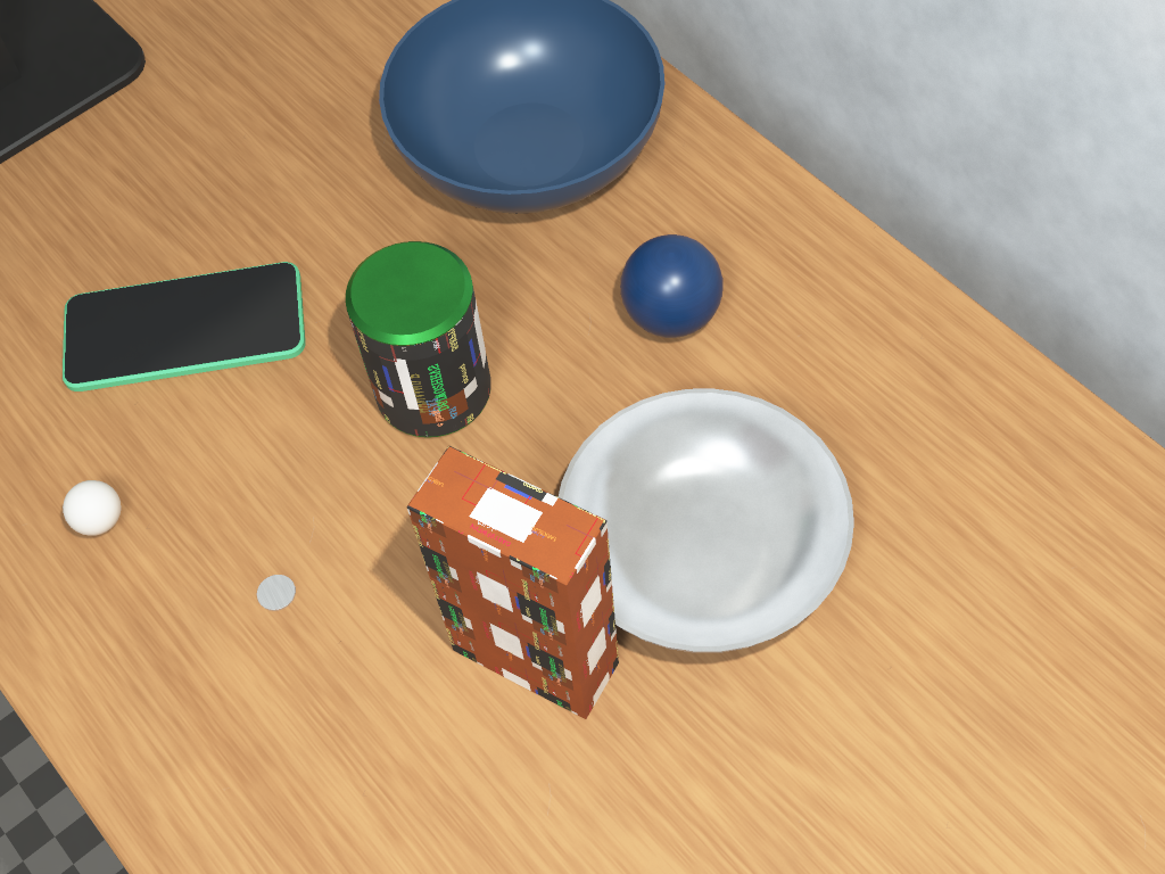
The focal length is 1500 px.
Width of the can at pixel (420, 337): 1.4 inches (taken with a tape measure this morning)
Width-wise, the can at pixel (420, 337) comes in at 1.4 inches.
